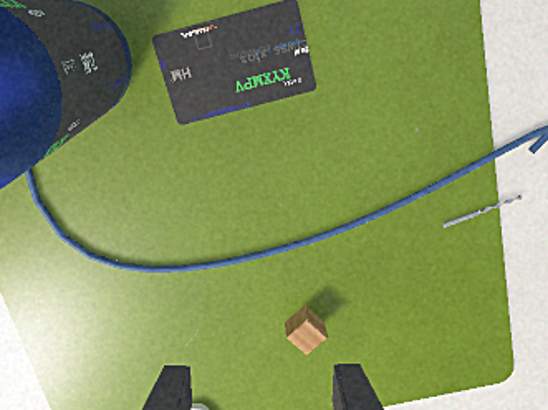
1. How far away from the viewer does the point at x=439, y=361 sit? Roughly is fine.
38 cm
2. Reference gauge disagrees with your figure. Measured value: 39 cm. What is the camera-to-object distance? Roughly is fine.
39 cm
